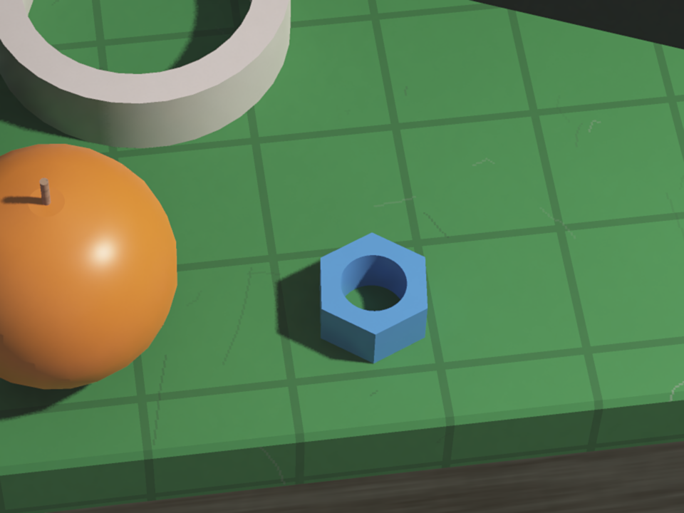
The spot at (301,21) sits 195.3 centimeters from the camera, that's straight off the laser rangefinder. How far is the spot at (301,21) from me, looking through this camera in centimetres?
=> 195.3 cm
